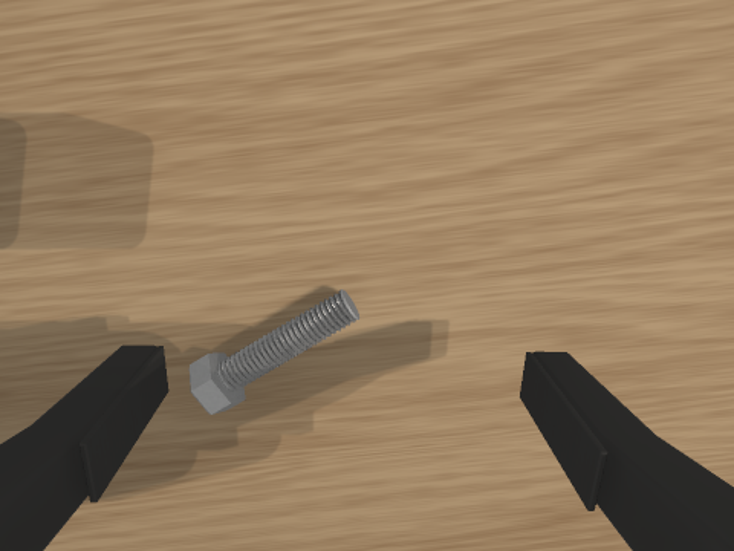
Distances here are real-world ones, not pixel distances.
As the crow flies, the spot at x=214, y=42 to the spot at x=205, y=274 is 0.049m.
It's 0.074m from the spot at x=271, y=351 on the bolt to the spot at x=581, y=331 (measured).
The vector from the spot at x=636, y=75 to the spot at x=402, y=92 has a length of 0.048m.
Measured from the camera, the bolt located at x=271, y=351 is 0.106m away.
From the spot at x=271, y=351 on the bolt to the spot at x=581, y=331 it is 0.074m.
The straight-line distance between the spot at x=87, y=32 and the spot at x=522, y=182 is 0.094m.
